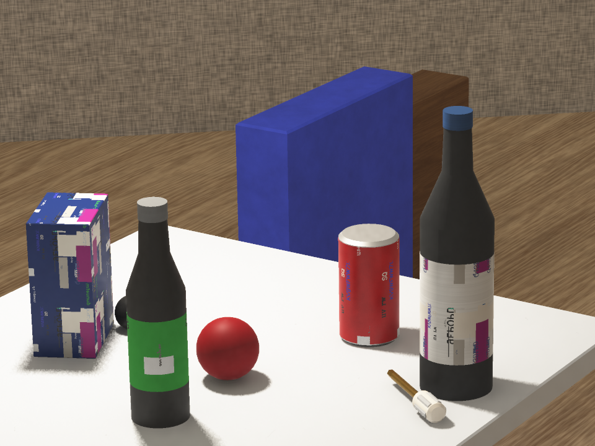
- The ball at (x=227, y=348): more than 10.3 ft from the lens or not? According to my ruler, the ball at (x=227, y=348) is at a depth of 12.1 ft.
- yep
